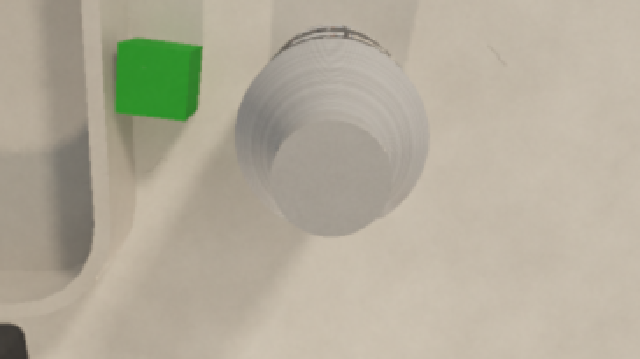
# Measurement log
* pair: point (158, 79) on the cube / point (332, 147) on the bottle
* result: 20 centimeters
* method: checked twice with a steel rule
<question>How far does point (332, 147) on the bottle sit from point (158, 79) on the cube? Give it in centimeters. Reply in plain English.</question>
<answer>The answer is 20 centimeters.</answer>
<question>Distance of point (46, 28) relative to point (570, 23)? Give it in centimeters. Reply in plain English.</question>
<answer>It comes to 31.7 centimeters.</answer>
